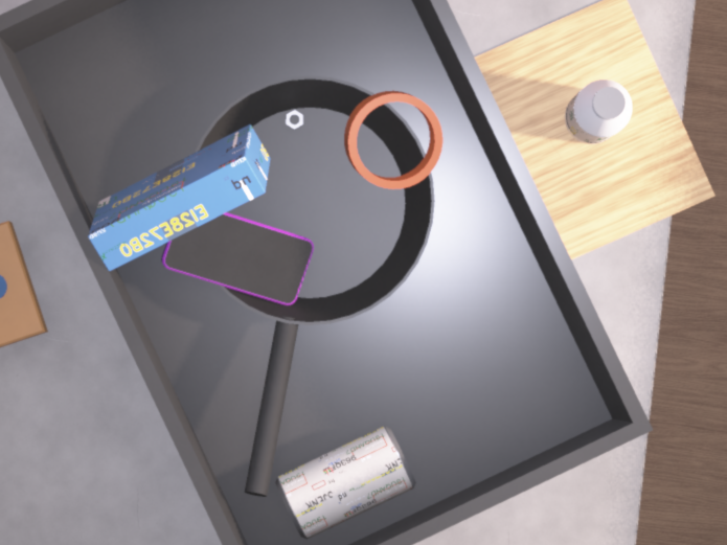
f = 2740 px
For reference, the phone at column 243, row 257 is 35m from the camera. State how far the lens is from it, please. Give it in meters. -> That 35m doesn't fit this picture. I'd estimate 2.62m.
